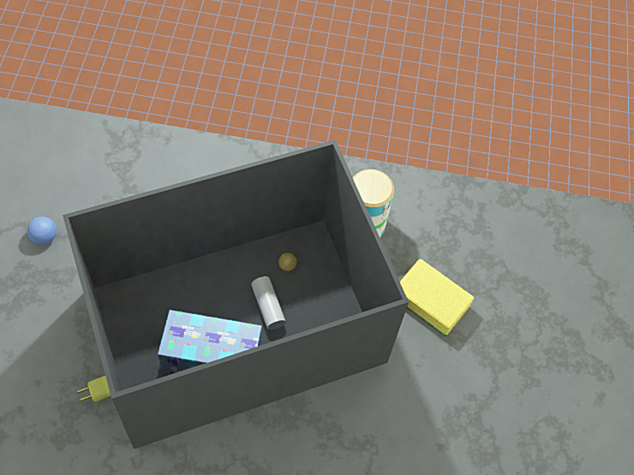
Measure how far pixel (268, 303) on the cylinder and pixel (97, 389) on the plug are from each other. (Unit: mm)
About 270 mm apart.
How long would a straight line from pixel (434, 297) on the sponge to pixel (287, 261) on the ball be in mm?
Around 228 mm, point to point.
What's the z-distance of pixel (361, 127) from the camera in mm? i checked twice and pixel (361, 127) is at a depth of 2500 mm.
It's 2500 mm away.
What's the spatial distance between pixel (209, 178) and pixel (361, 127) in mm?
I get 1313 mm.
